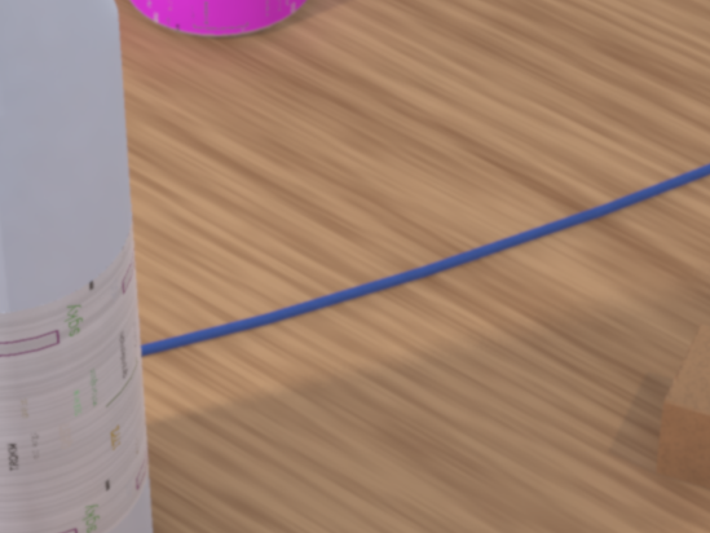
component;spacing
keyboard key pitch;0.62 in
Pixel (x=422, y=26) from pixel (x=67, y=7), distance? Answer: Roughly 16.6 in.
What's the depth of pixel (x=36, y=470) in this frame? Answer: Roughly 35.9 in.
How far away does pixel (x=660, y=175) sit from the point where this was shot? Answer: Roughly 45.3 in.
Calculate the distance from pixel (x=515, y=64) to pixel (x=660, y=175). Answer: Roughly 3.6 in.
